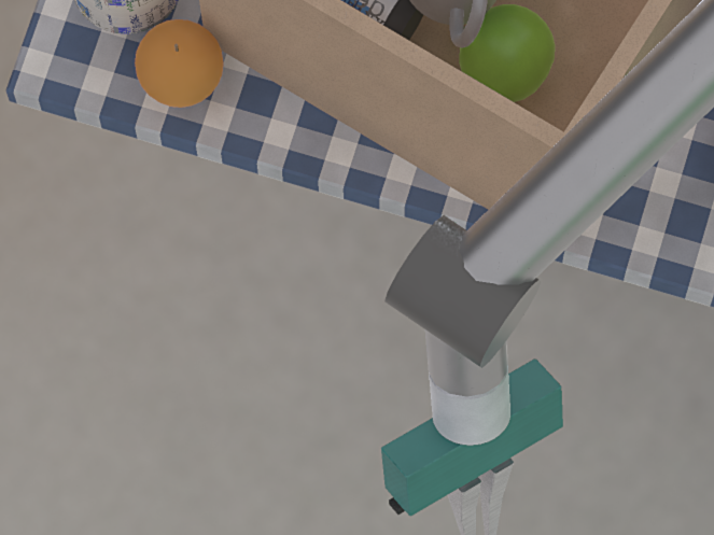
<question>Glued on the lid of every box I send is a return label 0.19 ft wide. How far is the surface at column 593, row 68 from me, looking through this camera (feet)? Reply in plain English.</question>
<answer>Looks like 8.5 ft.</answer>
